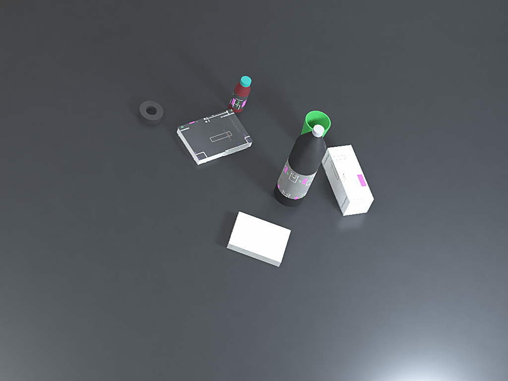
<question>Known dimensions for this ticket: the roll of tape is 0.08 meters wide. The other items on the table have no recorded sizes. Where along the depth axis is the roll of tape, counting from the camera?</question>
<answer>6.27 meters</answer>
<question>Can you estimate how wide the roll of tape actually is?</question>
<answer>0.08 meters</answer>
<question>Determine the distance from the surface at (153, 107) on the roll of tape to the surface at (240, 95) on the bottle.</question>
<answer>0.31 meters</answer>
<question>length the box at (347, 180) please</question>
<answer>0.25 meters</answer>
